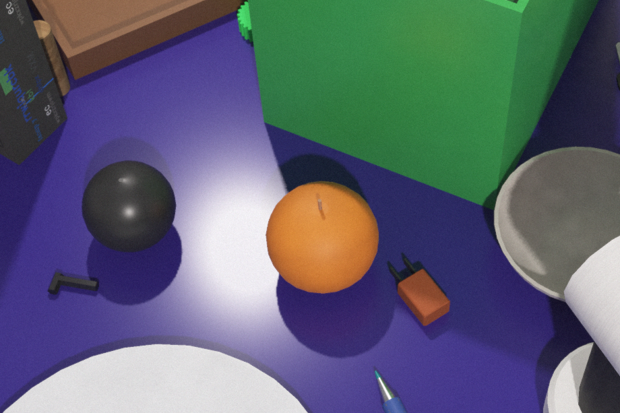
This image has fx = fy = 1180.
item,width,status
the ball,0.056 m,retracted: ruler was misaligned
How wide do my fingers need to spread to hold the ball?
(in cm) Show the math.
Depth ~ 85.0 cm
Edges: (81, 206), (175, 206)
Size in the image = 175 - 81 = 94 px
True size = depth * size in the image / focal length = 85.0 * 94 / 1180 = 6.8 cm
